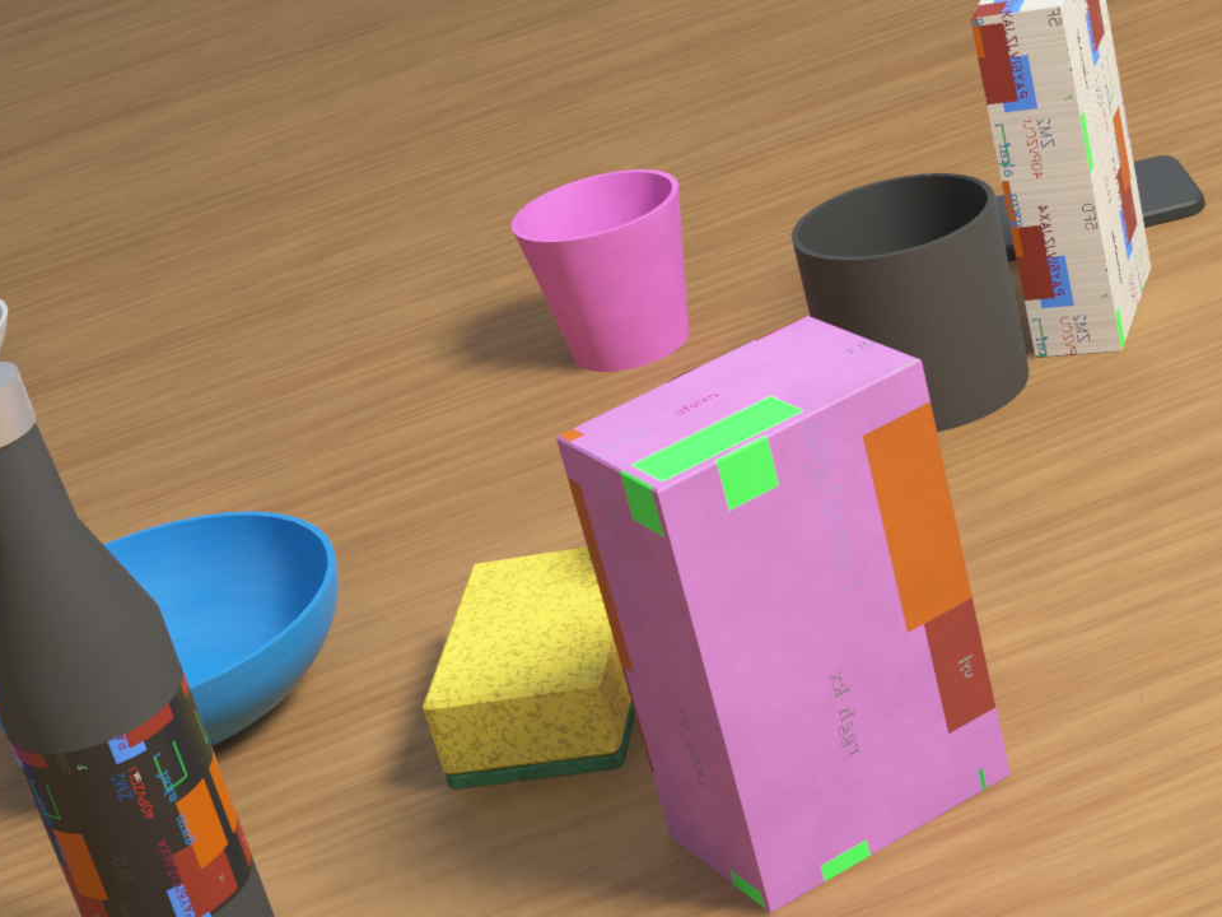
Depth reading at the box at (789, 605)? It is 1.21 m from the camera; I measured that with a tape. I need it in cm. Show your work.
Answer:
Depth = 121.0 cm (your figure)
So the depth is 121.0 cm.
